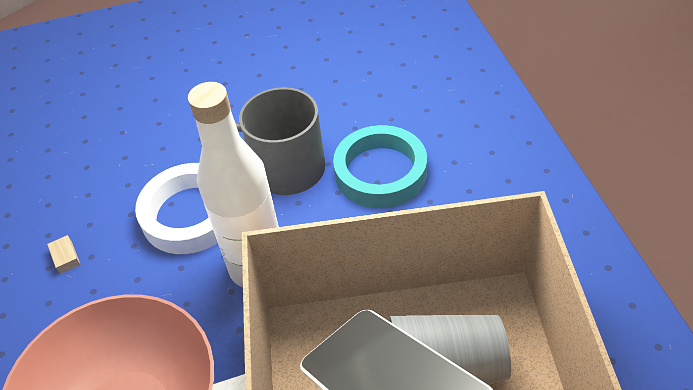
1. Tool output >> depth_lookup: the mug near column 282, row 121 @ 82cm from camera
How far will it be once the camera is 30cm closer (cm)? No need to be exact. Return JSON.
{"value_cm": 52}
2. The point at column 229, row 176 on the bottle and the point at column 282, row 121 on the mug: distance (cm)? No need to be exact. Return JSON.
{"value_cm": 23}
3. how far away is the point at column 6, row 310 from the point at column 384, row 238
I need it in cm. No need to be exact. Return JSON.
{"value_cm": 39}
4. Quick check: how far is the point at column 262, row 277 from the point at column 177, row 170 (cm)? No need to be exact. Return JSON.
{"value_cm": 21}
